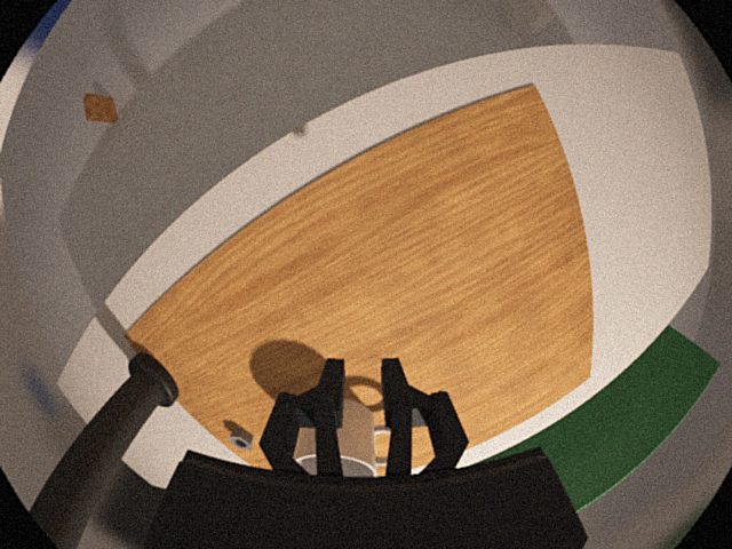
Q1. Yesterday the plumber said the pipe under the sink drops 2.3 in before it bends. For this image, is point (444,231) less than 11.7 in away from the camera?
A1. yes

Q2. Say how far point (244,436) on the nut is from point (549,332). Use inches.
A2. 16.3

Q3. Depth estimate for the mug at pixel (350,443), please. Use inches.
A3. 8.2

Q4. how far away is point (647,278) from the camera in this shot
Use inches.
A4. 8.7

